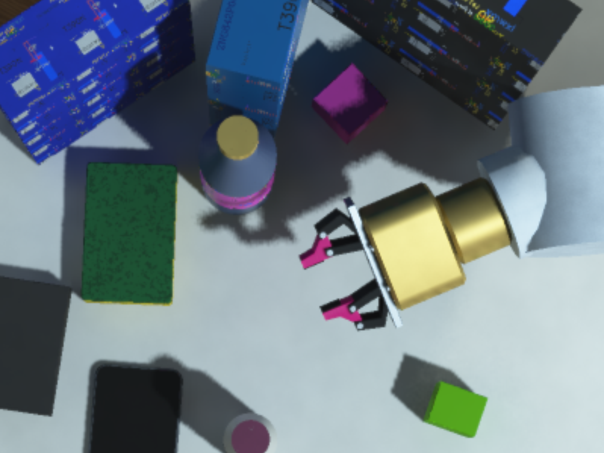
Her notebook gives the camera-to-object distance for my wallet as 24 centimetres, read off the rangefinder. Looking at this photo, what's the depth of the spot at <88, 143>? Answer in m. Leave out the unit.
1.82
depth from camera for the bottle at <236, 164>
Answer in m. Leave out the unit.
1.63
